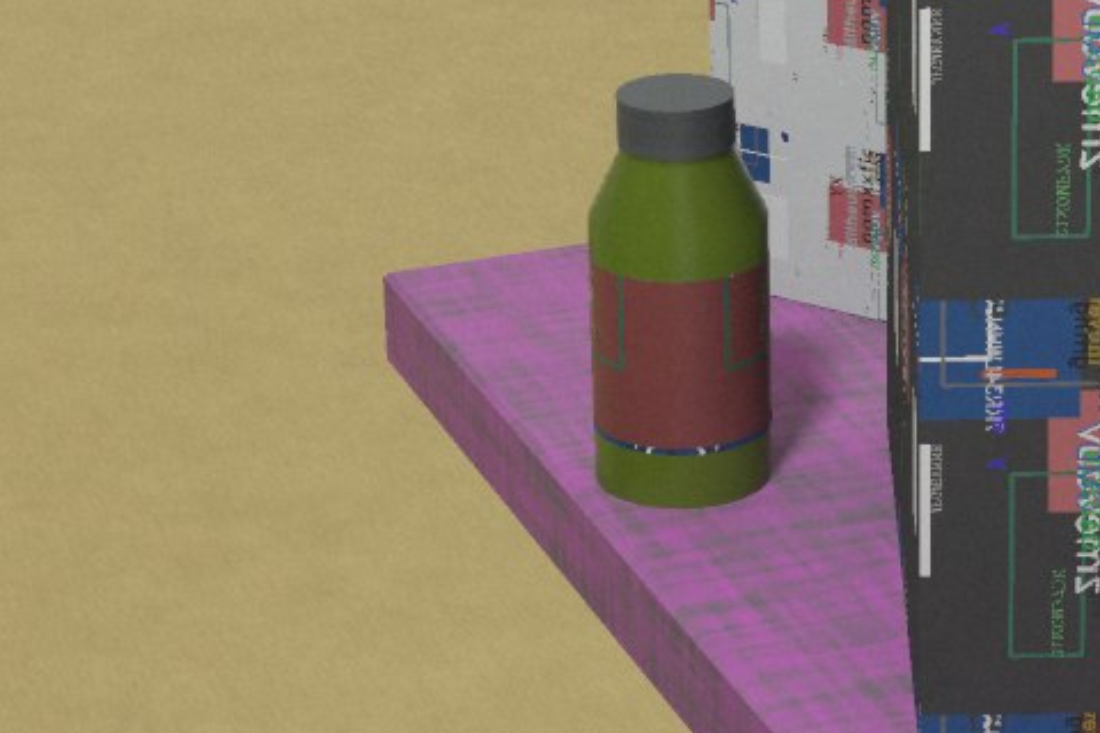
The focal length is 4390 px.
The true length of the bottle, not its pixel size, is 11.1 cm.
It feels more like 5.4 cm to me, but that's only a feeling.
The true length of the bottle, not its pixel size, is 11.1 cm.
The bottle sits 110.4 cm from the camera.
